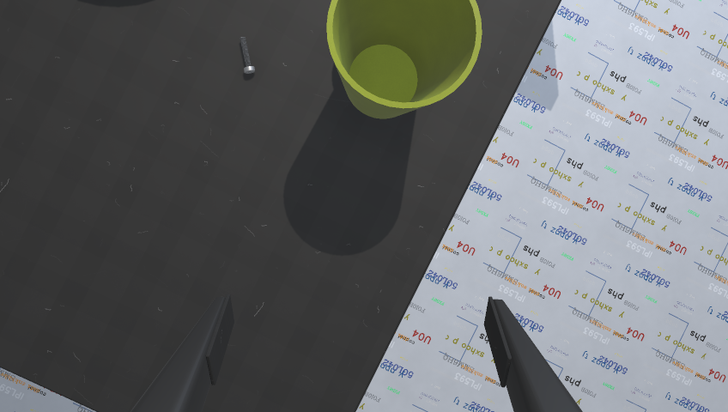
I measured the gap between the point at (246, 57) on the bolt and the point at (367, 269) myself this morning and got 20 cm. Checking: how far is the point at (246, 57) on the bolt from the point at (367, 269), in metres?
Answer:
0.2
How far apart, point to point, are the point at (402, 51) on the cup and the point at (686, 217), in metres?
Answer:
1.203
